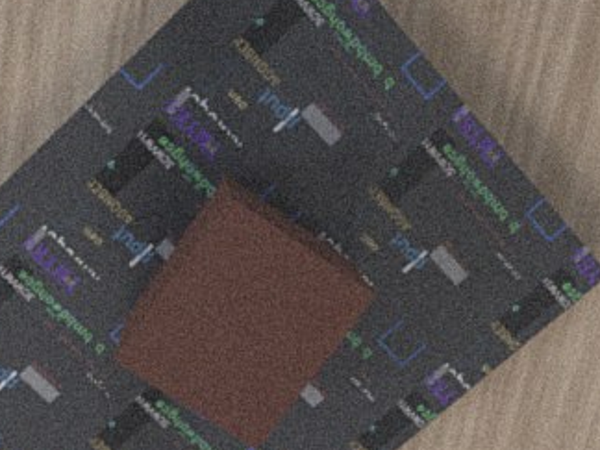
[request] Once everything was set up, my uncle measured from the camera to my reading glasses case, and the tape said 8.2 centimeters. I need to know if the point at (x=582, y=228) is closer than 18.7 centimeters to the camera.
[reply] no
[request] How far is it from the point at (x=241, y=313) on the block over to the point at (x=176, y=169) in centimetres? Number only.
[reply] 5
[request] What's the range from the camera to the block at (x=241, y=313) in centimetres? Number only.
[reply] 21.6
